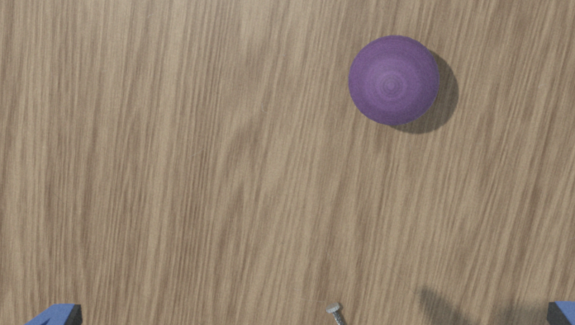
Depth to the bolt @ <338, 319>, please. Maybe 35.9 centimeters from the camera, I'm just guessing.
About 35.3 centimeters
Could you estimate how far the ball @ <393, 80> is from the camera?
About 28.5 centimeters
